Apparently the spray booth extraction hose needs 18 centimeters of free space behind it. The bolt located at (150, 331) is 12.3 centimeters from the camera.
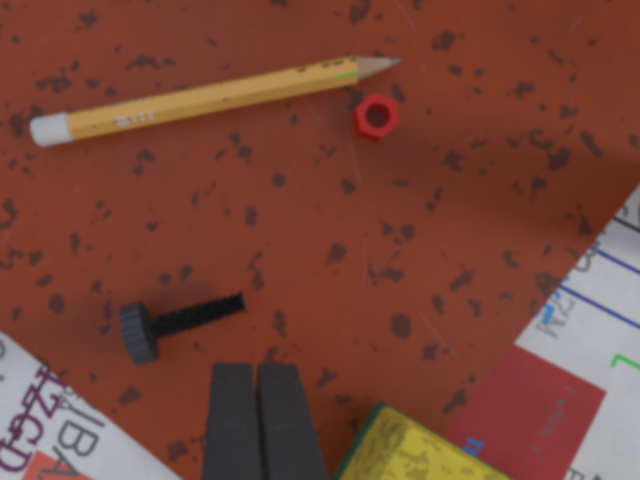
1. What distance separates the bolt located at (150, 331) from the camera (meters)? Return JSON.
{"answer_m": 0.123}
